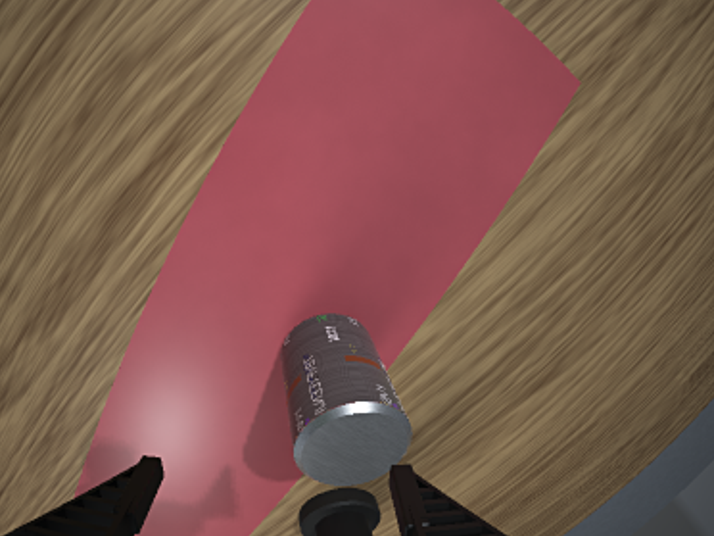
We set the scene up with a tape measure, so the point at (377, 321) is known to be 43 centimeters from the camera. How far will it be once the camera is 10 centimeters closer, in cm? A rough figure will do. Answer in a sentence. It works out to 33 centimeters.
